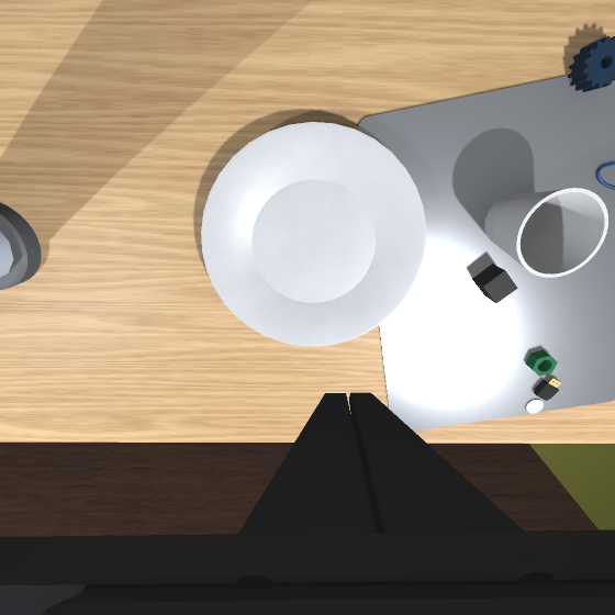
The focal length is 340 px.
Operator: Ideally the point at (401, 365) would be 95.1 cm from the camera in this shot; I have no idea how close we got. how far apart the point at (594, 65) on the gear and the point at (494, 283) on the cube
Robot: 19.6 cm
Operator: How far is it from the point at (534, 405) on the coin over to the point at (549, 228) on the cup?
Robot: 23.8 cm
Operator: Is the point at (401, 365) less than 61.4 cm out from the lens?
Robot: Yes
